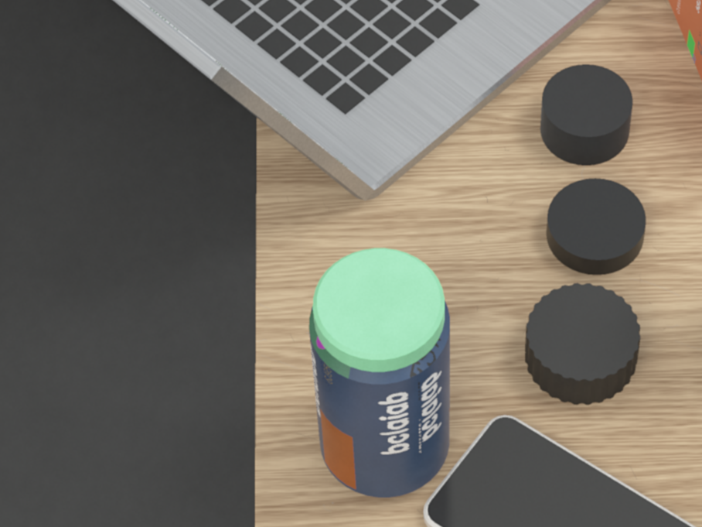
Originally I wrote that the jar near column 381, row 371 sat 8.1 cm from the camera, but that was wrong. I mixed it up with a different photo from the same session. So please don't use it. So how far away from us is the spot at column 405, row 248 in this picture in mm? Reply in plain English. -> That's 1278 millimetres.
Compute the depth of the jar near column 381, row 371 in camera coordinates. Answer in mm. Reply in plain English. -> About 1089 millimetres.
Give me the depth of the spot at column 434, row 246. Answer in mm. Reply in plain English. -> It's roughly 1278 millimetres from the lens.
